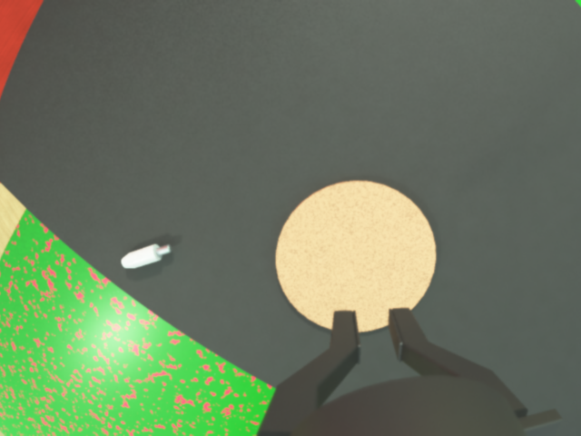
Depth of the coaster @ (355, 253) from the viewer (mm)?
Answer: The scene depth at the coaster @ (355, 253) is 218 millimeters.
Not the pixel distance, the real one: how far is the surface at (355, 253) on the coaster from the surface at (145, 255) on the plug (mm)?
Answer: A string stretched from the surface at (355, 253) on the coaster to the surface at (145, 255) on the plug would measure 137 millimeters.
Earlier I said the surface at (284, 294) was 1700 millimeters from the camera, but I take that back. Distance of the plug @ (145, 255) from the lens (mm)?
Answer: The scene depth at the plug @ (145, 255) is 225 millimeters.
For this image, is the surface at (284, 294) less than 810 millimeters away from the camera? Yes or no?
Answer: yes
